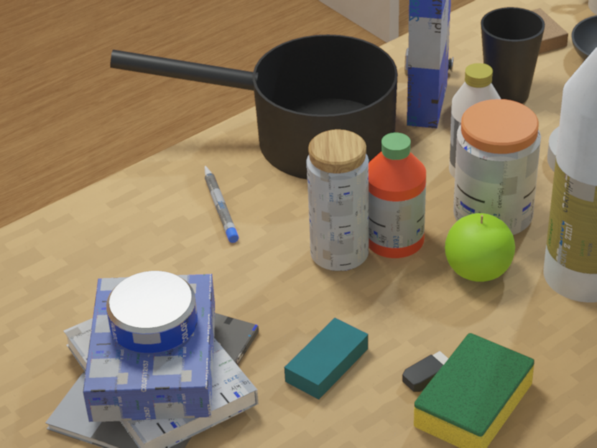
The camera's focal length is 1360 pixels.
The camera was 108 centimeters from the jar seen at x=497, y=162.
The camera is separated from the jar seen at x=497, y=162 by 108 centimeters.
